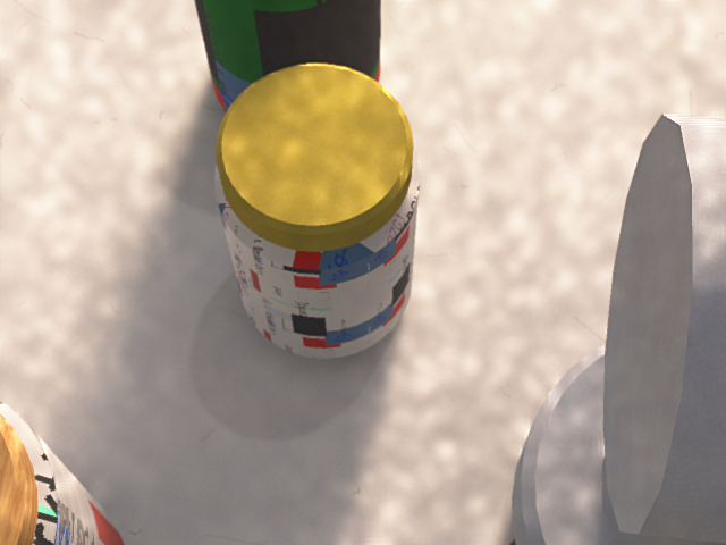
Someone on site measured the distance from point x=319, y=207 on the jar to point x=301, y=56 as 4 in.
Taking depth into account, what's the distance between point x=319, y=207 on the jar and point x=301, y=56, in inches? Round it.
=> 4 in
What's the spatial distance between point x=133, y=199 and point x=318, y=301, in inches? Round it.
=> approx. 5 in
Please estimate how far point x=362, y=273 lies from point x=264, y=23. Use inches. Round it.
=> approx. 4 in
